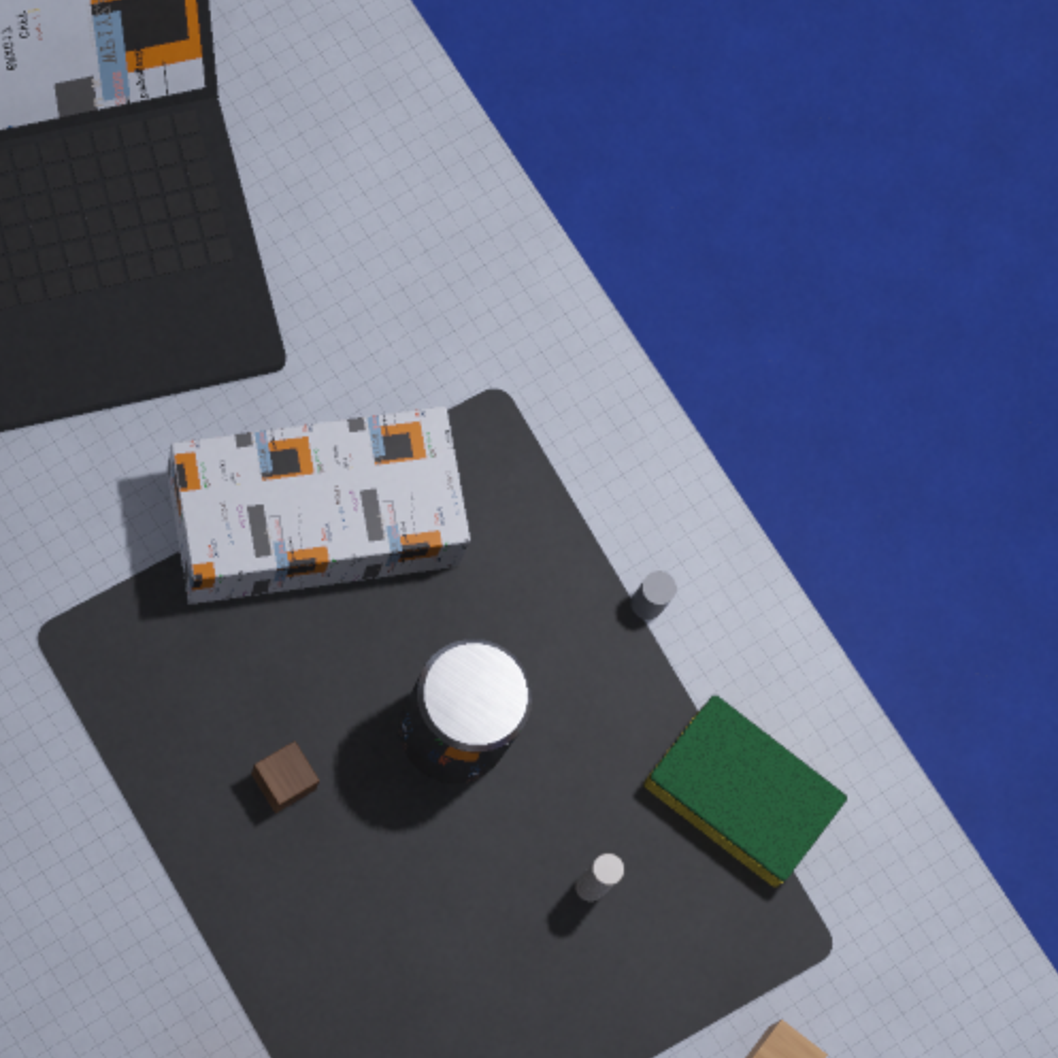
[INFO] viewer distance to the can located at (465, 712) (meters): 2.07
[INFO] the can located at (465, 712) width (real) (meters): 0.07
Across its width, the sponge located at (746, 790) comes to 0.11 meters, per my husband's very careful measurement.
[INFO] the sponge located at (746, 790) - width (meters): 0.11
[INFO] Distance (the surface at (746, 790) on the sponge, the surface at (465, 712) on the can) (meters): 0.21
